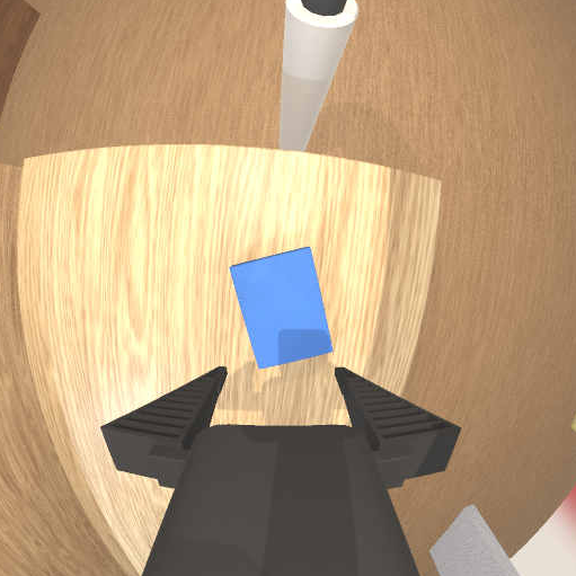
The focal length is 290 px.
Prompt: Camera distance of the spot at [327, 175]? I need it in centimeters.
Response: 28.1 centimetres.

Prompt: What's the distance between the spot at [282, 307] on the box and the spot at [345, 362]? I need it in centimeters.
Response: 10.7 centimetres.

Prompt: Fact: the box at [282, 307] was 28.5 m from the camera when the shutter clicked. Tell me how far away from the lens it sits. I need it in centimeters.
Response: 28.5 m can't be right. It looks like about 28.5 centimetres.

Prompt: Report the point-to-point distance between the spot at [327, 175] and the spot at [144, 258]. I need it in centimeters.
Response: 21.9 centimetres.

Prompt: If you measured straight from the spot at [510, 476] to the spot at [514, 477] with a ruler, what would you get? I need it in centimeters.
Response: 10.8 centimetres.

